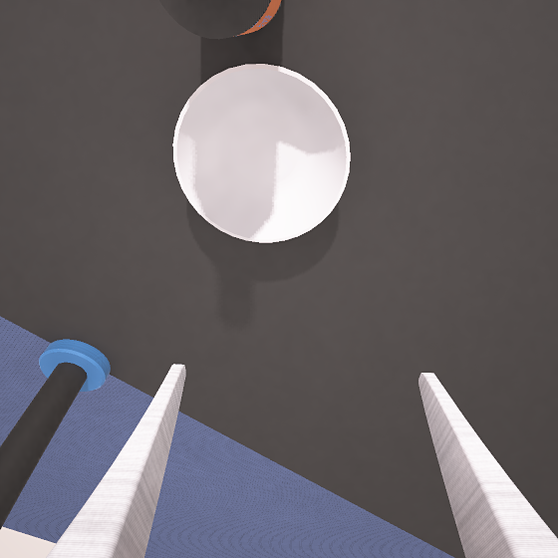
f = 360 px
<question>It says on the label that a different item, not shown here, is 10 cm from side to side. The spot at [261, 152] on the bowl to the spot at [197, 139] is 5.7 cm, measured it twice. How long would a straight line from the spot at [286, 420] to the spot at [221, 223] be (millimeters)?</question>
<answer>376</answer>
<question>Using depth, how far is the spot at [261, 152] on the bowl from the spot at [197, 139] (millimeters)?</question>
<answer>57</answer>
